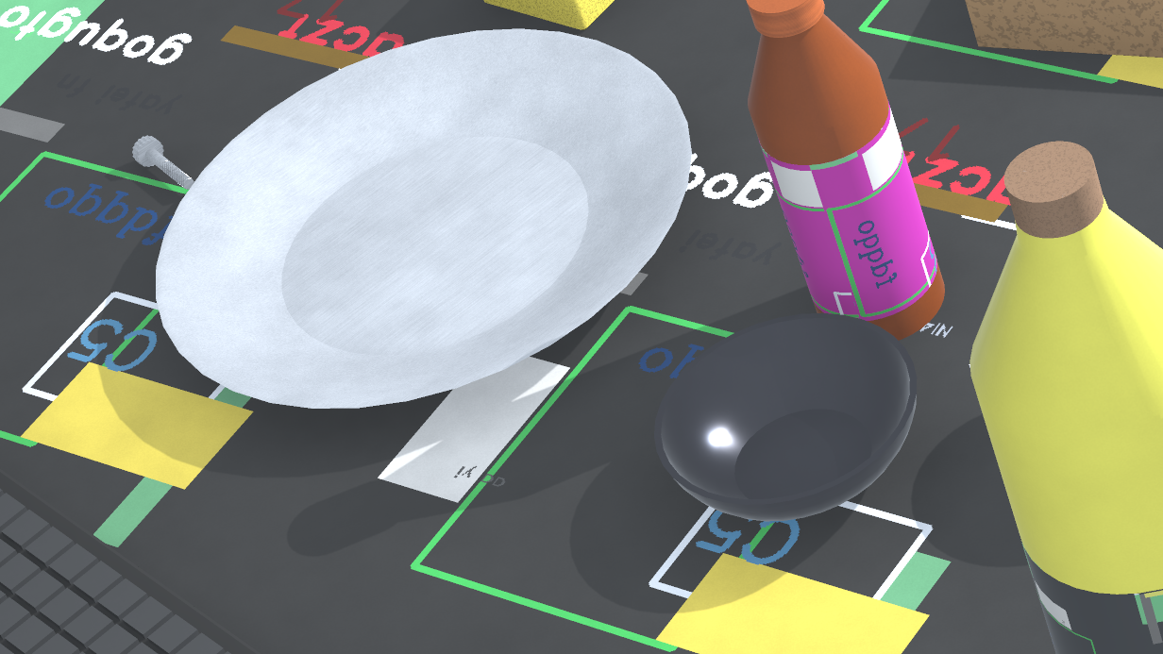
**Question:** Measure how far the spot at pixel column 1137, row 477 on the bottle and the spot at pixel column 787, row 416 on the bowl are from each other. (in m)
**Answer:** Approximately 0.39 m.

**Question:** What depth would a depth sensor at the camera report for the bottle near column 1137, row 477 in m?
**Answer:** Approximately 1.41 m.

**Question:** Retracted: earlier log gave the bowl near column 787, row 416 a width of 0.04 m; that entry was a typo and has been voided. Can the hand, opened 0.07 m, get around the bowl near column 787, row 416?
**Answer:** No.

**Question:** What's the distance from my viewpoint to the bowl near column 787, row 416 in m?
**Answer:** Approximately 1.79 m.

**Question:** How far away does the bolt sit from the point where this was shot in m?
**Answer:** Approximately 2.04 m.

